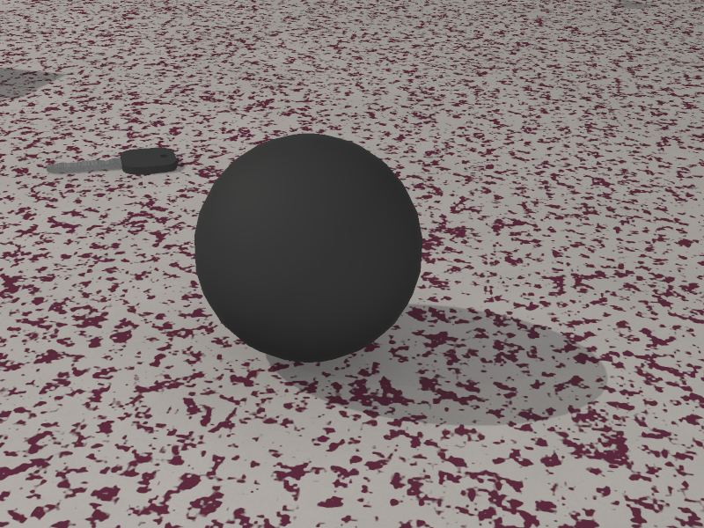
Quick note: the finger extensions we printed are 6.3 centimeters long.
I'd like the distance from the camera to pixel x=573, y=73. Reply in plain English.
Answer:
Approximately 60.5 centimeters.
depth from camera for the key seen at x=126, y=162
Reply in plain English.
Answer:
43.6 centimeters or so.
